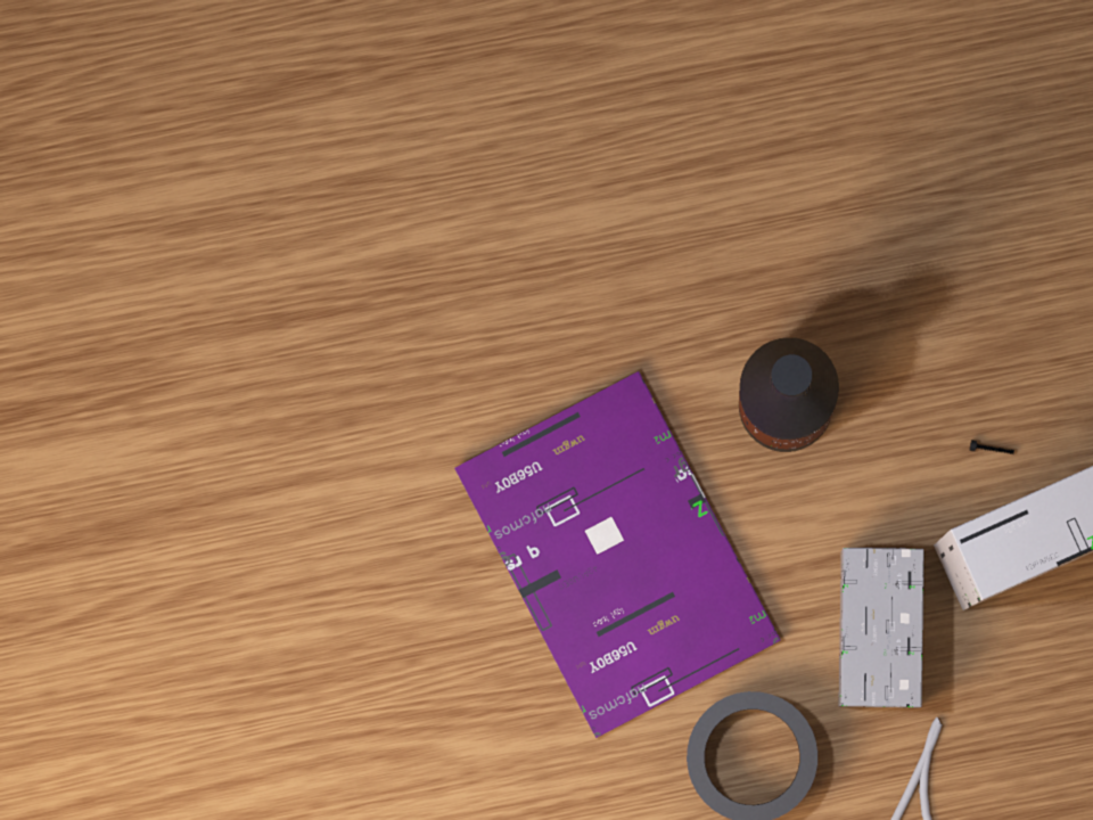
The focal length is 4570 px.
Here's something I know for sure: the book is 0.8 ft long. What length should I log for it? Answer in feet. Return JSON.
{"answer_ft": 0.8}
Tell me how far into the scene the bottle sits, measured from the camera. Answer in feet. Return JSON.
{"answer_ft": 11.1}
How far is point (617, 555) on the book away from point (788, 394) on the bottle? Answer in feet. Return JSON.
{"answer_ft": 1.1}
